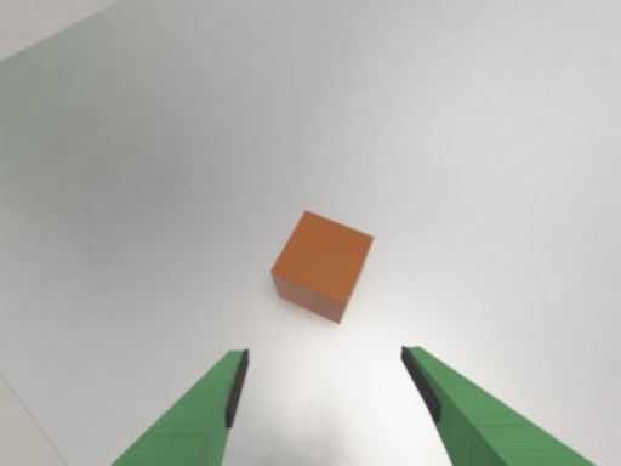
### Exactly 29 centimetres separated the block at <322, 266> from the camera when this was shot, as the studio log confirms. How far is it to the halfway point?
14.5 centimetres

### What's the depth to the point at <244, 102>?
About 50.7 centimetres

